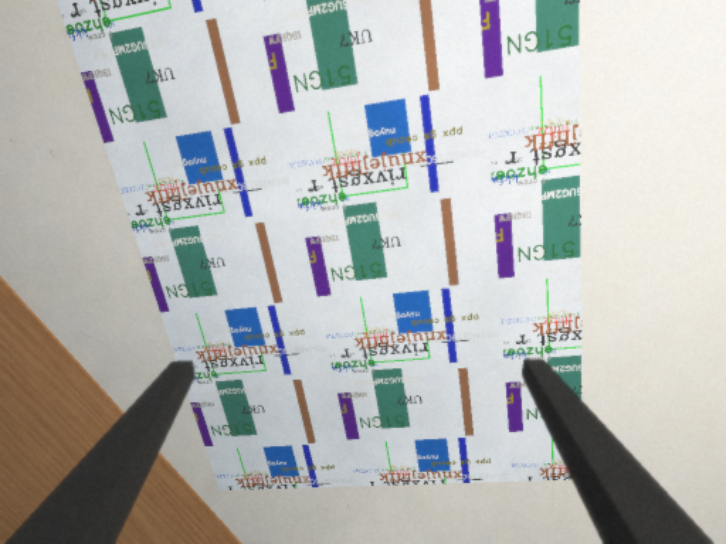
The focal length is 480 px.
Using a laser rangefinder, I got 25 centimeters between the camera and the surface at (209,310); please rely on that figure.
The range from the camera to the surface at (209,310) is 25 centimeters.
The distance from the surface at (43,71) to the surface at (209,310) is 13 centimeters.
